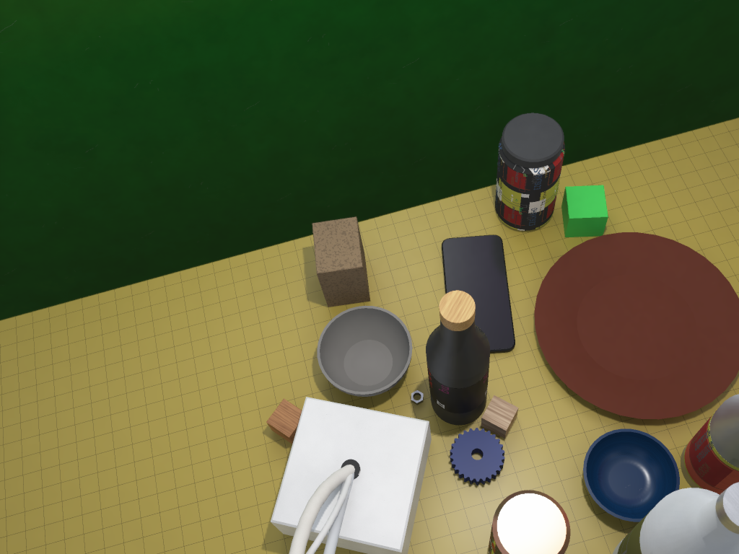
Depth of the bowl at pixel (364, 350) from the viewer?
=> About 90.8 cm
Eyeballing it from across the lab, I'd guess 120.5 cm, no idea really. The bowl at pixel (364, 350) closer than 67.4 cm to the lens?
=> Nope
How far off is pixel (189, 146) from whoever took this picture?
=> About 119.7 cm
